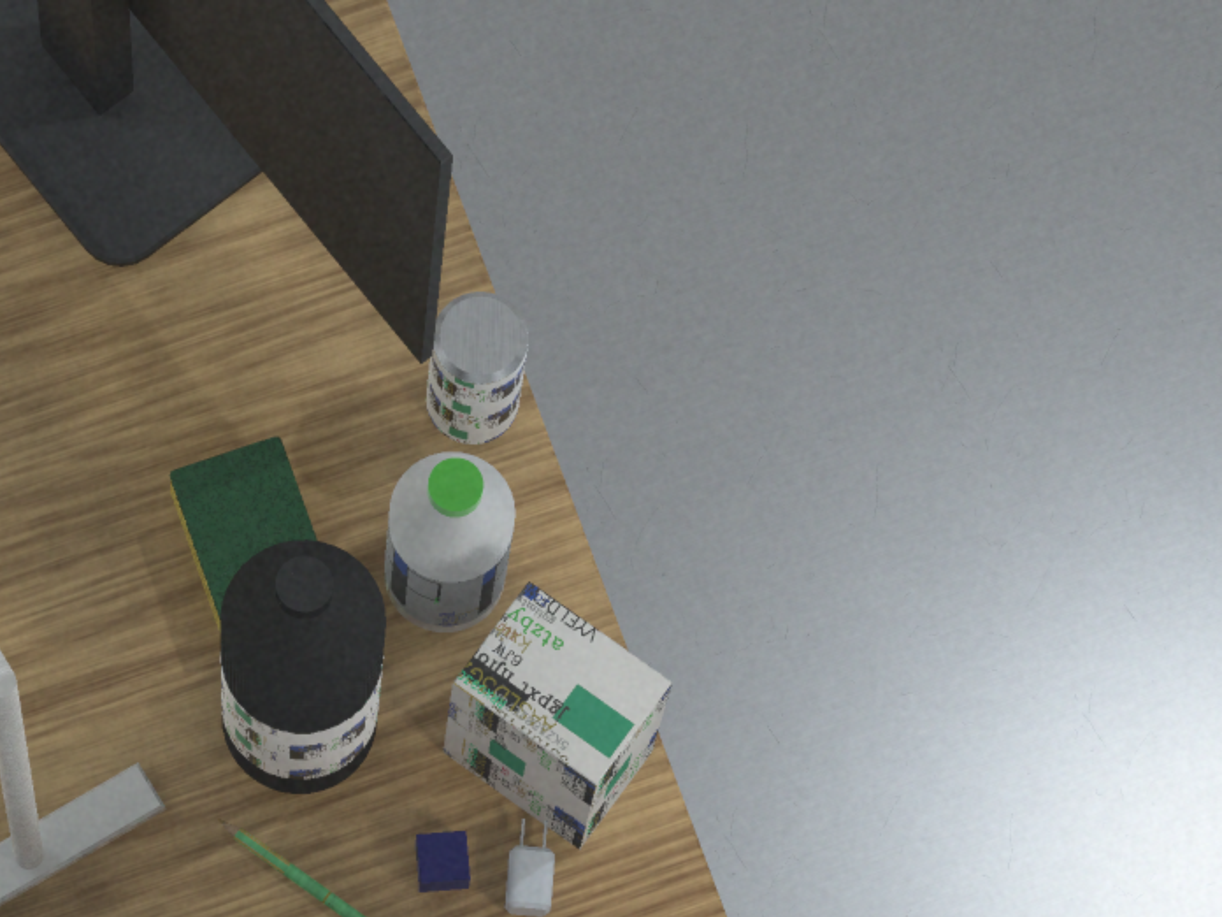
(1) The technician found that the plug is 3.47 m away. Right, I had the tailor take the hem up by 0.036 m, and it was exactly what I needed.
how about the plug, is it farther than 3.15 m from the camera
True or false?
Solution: True.
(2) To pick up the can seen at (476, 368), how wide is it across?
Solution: 0.05 m.
